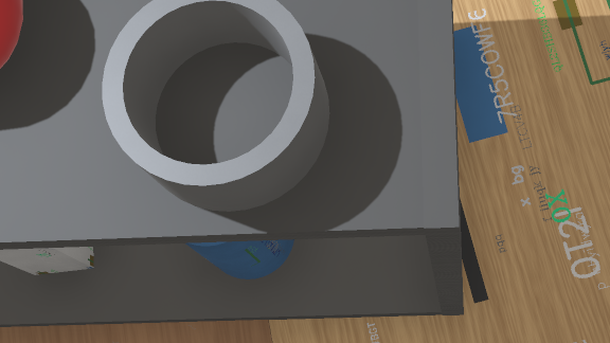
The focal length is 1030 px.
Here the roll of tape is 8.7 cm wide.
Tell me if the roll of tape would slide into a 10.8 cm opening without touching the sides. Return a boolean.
true
